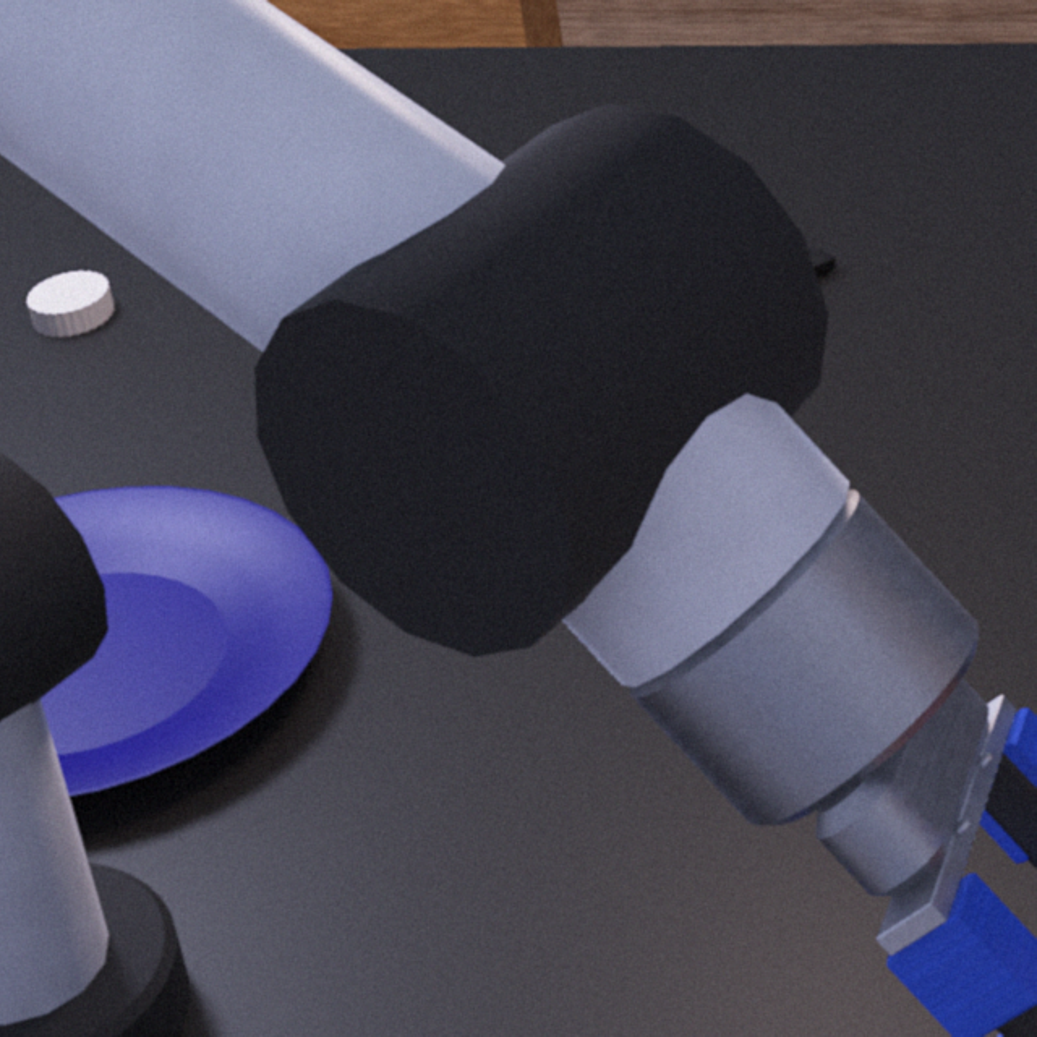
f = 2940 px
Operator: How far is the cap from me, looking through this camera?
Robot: 165 centimeters or so.
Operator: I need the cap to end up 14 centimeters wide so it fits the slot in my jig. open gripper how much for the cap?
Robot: It's about 5 centimeters across.
